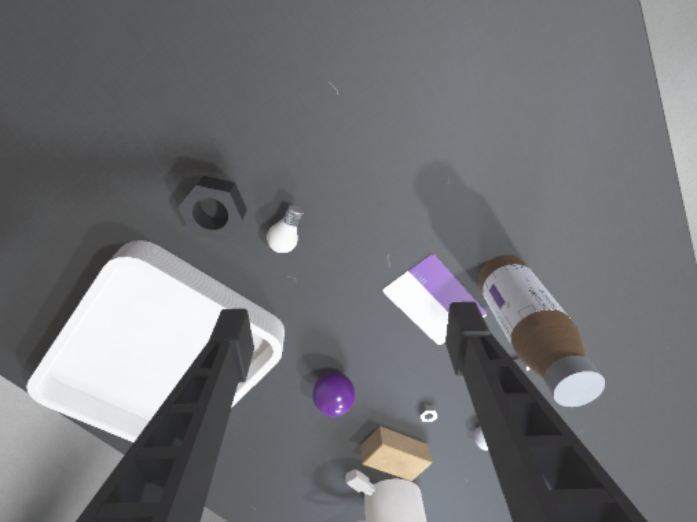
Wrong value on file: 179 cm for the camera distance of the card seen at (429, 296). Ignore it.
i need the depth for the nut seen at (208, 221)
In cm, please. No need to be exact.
30
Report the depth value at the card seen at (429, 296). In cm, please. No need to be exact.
36
